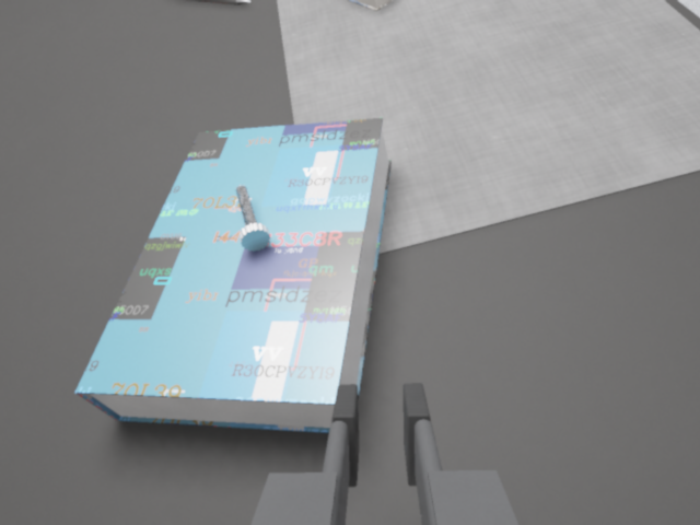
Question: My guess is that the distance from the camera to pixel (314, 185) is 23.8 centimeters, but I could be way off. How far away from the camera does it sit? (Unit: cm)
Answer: 28.2 cm

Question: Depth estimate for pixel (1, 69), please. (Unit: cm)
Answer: 53.5 cm

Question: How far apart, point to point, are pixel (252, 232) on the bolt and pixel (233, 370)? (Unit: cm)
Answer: 6.6 cm

